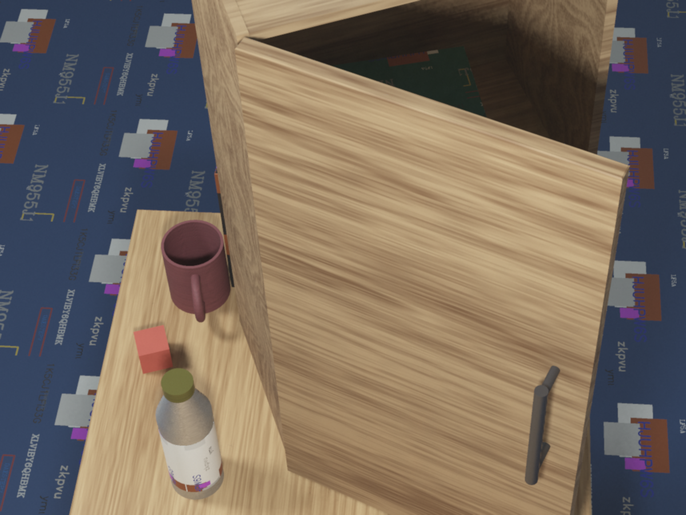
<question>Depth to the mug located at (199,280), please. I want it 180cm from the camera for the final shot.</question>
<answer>161.3cm</answer>
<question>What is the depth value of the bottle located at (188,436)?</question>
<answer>143.9cm</answer>
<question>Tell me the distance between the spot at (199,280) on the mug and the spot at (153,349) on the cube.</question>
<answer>8.6cm</answer>
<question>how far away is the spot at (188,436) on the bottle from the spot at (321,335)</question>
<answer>20cm</answer>
